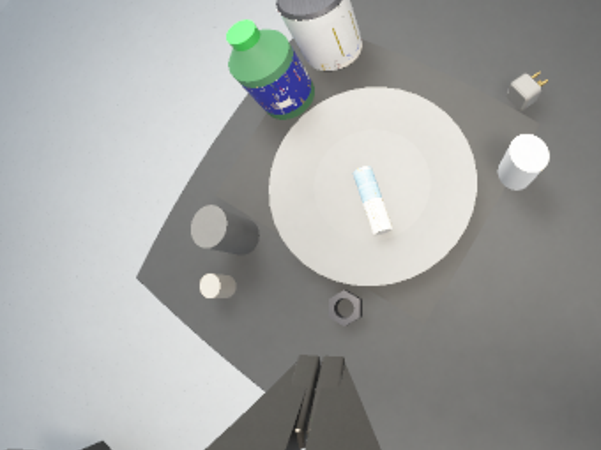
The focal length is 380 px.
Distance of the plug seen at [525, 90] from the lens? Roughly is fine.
roughly 34 cm
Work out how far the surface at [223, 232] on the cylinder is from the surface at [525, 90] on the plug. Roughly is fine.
roughly 34 cm
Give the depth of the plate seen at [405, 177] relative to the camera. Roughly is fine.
roughly 39 cm
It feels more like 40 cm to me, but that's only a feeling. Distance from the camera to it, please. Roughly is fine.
roughly 39 cm
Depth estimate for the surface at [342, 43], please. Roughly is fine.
roughly 40 cm
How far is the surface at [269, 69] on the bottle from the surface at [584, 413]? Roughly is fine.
roughly 49 cm
